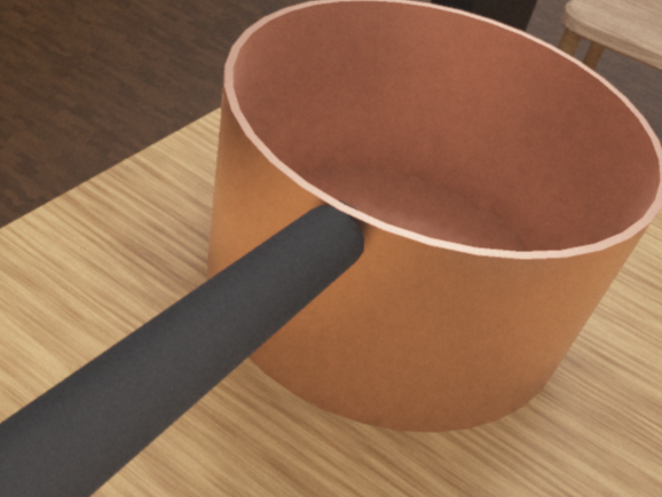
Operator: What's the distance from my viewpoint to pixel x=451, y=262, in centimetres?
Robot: 25.1 cm.
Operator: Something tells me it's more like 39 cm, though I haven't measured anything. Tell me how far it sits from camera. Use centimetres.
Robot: 25.1 cm.
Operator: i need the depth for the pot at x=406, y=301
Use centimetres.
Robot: 26.4 cm.
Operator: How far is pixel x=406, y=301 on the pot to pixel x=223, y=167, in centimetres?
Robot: 8.6 cm.
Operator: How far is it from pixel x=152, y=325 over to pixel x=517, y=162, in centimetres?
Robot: 25.7 cm.
